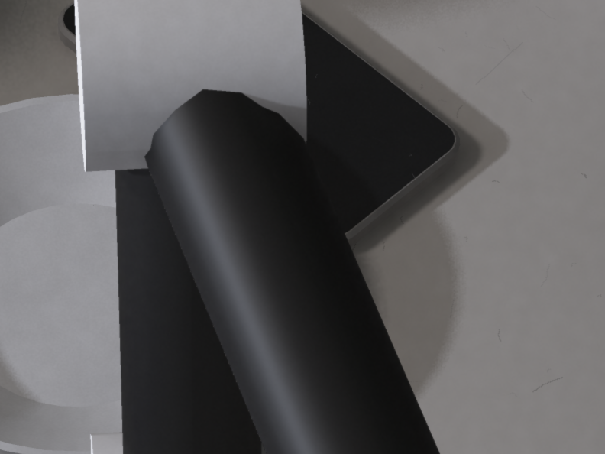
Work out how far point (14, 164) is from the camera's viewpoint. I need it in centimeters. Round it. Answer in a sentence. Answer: It's about 136 cm away.
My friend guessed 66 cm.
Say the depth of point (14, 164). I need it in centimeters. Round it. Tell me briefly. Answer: About 136 cm from the camera.
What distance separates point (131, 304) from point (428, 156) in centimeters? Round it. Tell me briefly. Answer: 32 cm
